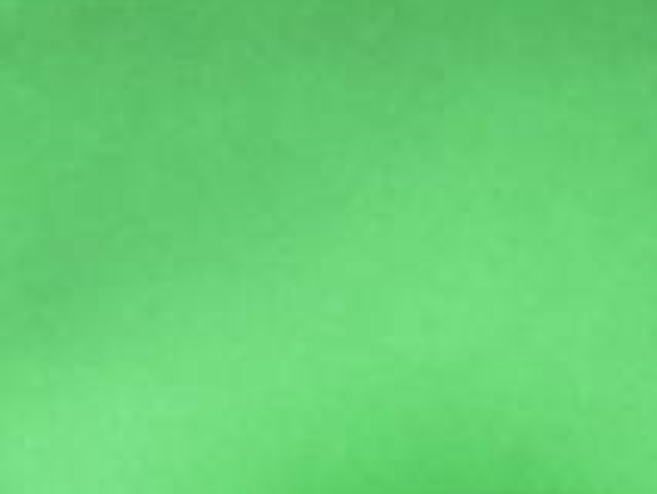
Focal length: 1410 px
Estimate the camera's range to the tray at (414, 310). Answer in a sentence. The range from the camera to the tray at (414, 310) is 177 millimetres.
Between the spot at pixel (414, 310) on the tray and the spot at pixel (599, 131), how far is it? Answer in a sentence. Measured point to point, the spot at pixel (414, 310) on the tray and the spot at pixel (599, 131) are 31 millimetres apart.
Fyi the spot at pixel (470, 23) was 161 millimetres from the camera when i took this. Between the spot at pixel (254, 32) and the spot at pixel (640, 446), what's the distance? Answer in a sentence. A string stretched from the spot at pixel (254, 32) to the spot at pixel (640, 446) would measure 70 millimetres.
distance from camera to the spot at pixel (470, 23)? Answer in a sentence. The scene depth at the spot at pixel (470, 23) is 161 millimetres.
